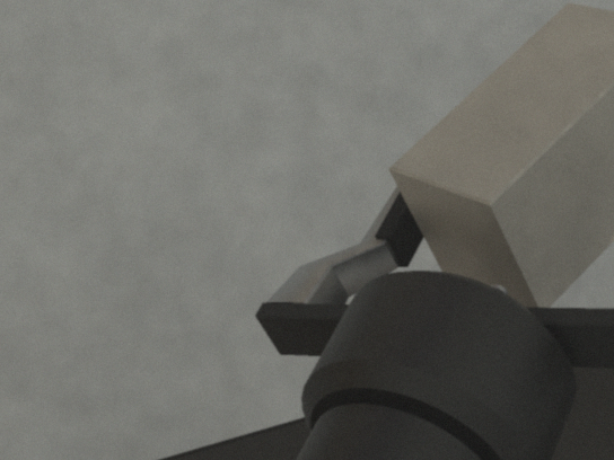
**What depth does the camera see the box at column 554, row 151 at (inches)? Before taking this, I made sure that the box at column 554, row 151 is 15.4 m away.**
It looks closer to 15.4 inches, so I'd double-check that 15.4 m.

